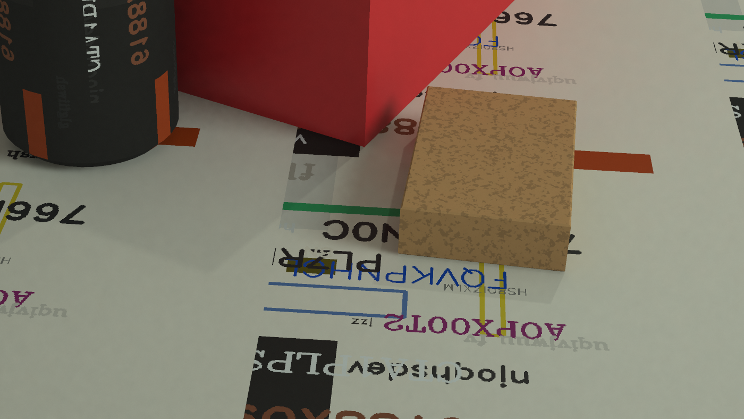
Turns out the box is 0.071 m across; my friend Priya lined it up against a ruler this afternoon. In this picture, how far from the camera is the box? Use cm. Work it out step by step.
Real size ≈ 7.1 cm (as stated)
Opposite edges: (409, 168), (572, 186)
Size in pixels = √((572 − 409)² + (186 − 168)²) = 164 px
Focal length ≈ 1490 px
Depth = focal length × real size ÷ size in pixels = 1490 × 7.1 ÷ 164 = 64.5 cm
